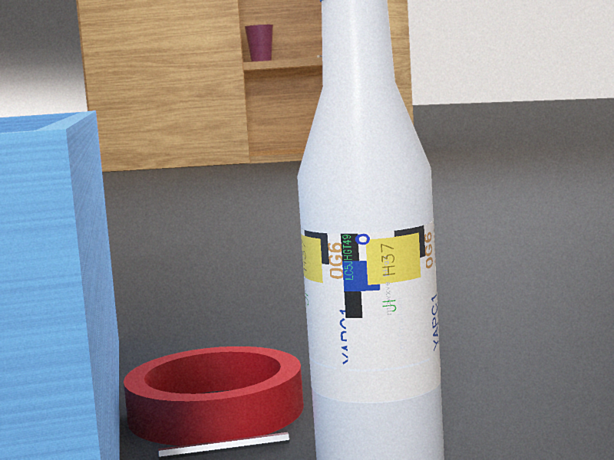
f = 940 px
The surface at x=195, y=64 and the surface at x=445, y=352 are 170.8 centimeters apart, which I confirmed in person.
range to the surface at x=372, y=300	39.9 centimeters.
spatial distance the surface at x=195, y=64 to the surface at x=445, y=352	170.8 centimeters.
